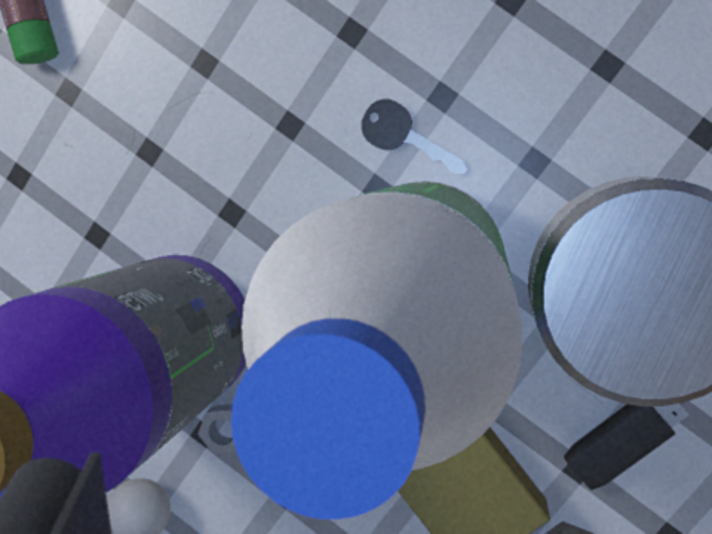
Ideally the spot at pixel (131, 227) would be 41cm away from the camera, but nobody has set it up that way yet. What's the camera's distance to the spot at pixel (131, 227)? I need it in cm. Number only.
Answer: 34.9
